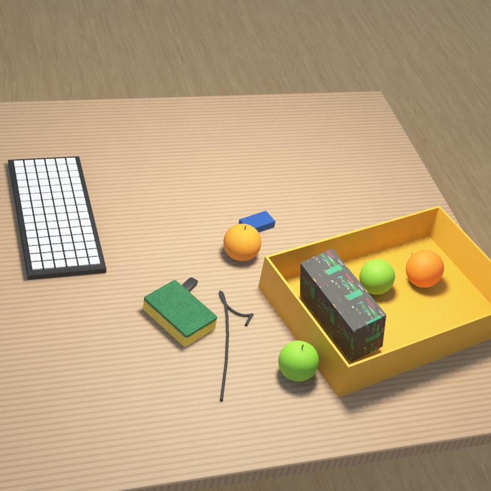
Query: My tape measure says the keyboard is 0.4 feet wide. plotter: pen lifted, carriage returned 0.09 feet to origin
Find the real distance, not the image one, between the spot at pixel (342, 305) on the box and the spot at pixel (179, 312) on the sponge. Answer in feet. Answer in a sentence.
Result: It comes to 0.8 feet.
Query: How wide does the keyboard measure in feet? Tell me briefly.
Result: 0.4 feet
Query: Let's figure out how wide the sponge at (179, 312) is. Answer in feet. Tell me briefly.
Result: 0.2 feet
